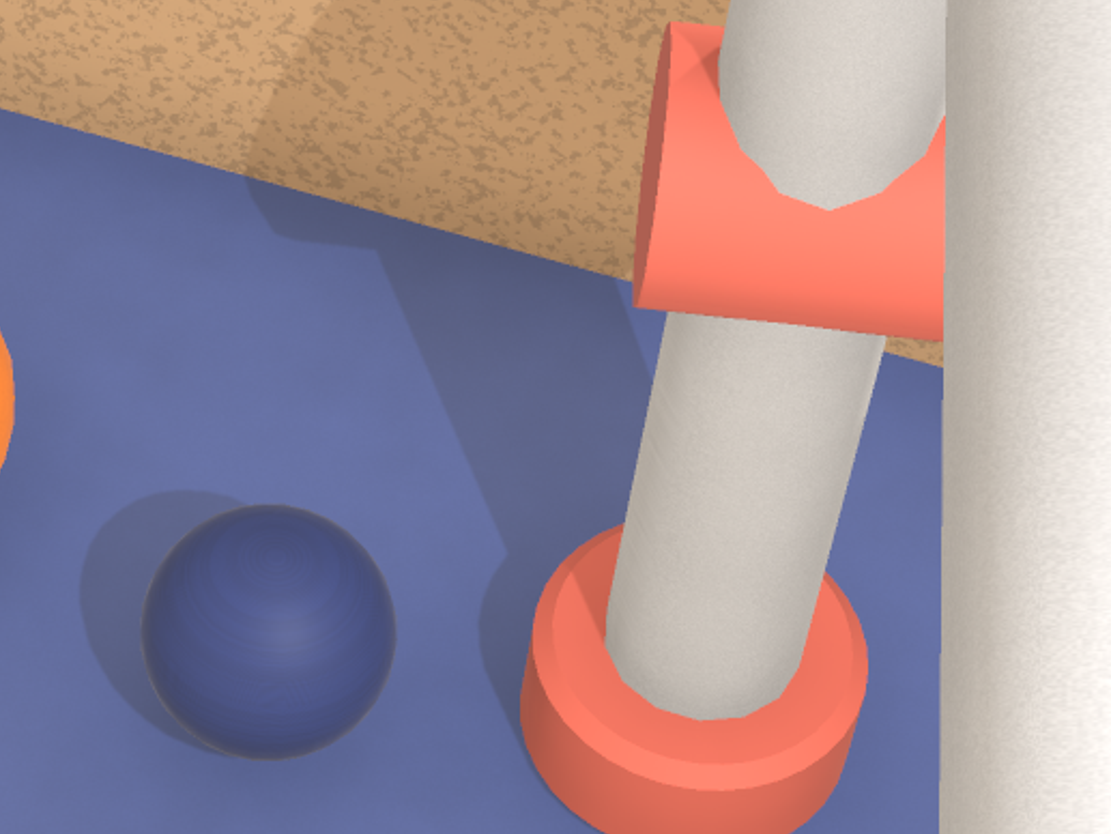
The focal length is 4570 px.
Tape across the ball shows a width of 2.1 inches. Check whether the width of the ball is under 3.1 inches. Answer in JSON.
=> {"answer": true}
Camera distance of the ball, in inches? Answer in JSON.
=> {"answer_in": 37.1}
